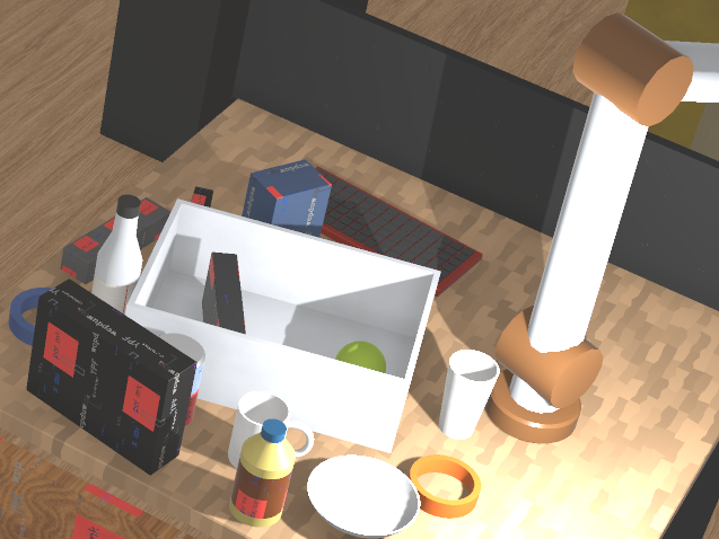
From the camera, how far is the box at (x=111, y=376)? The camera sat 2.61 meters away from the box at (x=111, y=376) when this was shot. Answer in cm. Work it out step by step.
Distance = 261.0 cm (given)
There's nothing to calculate: the depth is 261.0 cm.
